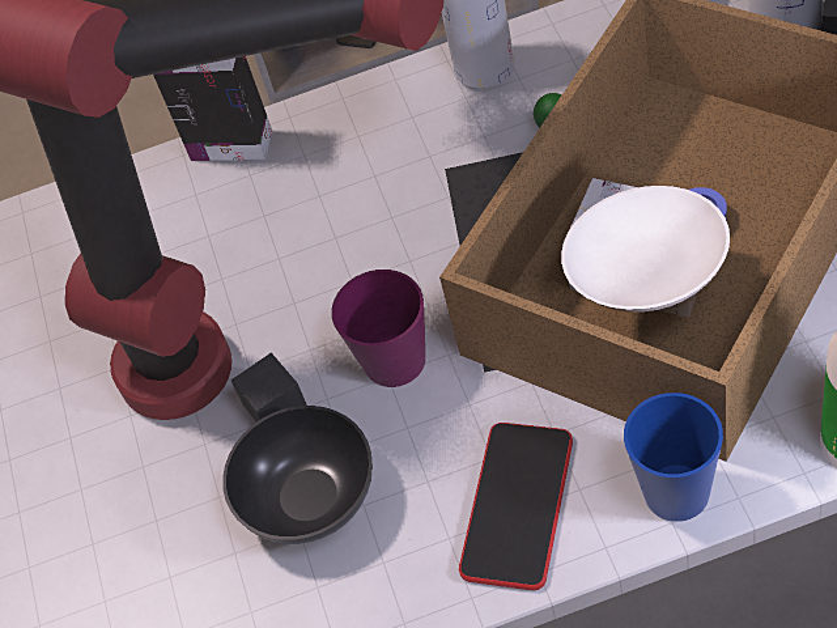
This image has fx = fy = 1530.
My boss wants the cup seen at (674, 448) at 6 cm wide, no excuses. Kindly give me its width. Maybe 7 cm.
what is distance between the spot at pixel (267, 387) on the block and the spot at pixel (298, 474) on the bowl Approximately 8 cm.
